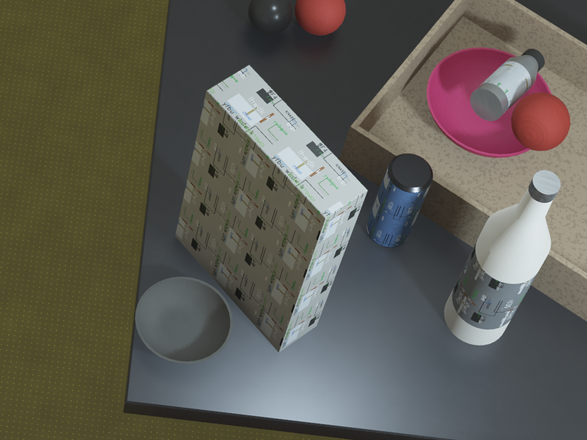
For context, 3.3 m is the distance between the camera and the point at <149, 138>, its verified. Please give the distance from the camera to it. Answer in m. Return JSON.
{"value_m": 3.3}

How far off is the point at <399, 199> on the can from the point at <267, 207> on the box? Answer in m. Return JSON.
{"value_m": 0.2}

